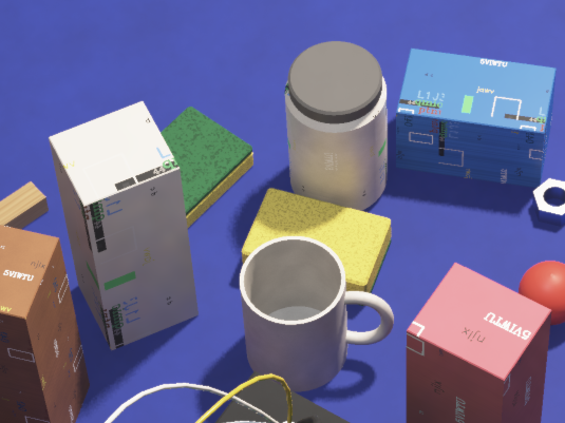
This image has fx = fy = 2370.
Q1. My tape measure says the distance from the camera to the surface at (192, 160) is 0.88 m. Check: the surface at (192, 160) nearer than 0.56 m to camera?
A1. No

